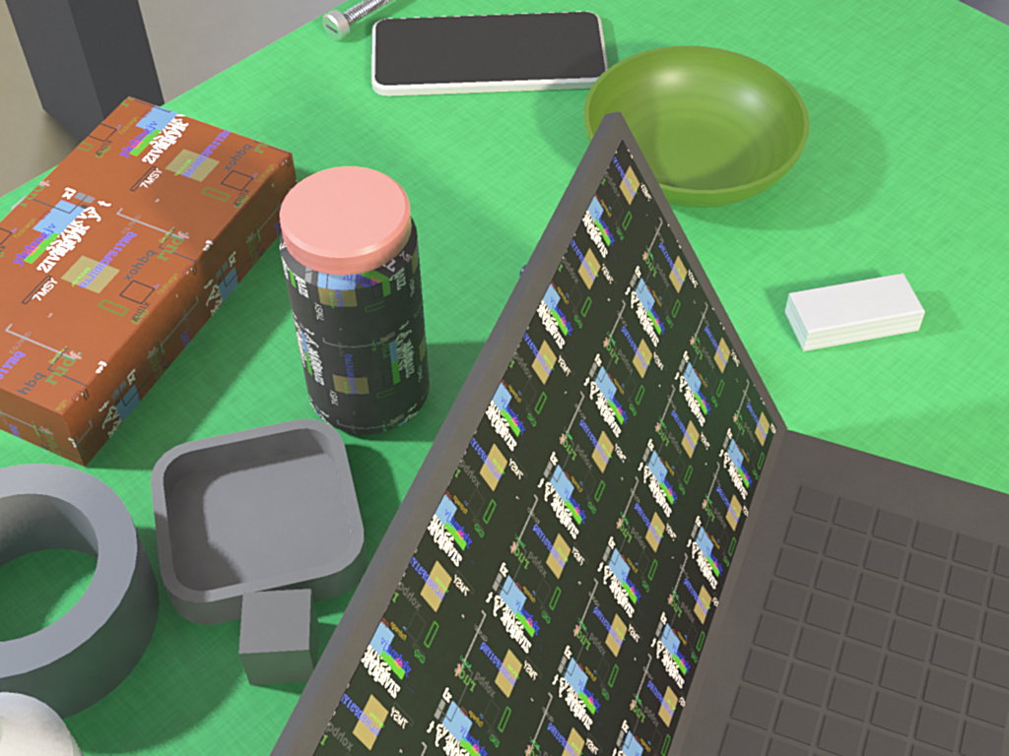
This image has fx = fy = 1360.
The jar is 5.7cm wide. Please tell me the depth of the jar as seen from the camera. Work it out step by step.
True size ~ 5.7 cm (as stated)
Edge pixels: (293, 312), (420, 287)
Size in pixels = sqrt((420 - 293)**2 + (312 - 287)**2) = 129 px
Depth = focal length * true size / size in pixels = 1360 * 5.7 / 129 = 60.1 cm
